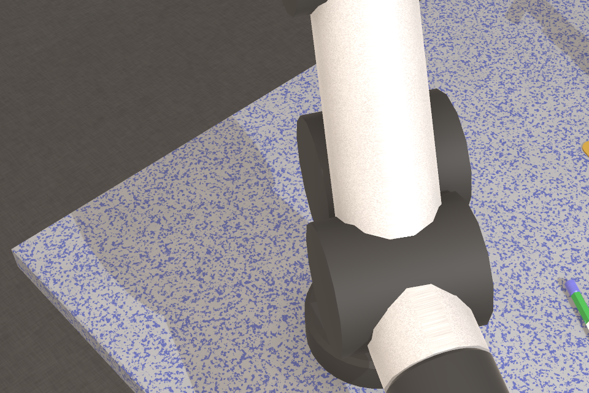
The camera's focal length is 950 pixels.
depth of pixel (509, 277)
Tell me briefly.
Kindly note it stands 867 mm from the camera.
867 mm, as you mentioned.
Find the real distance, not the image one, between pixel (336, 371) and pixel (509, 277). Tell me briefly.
Straight line: 193 mm.
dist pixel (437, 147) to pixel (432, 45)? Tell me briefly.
Straight line: 492 mm.
